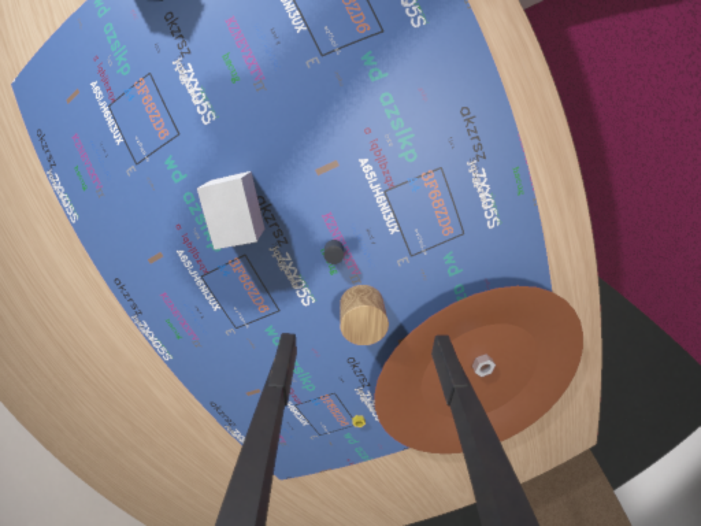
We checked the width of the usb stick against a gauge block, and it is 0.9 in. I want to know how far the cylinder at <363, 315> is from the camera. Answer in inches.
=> 10.2 in.
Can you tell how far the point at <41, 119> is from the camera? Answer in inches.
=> 8.2 in.
